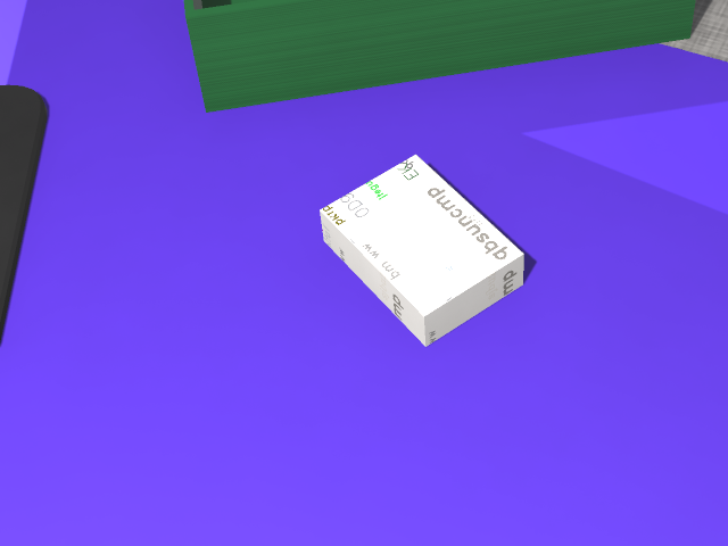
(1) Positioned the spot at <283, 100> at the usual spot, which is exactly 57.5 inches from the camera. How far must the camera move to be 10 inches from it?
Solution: 47.5 inches
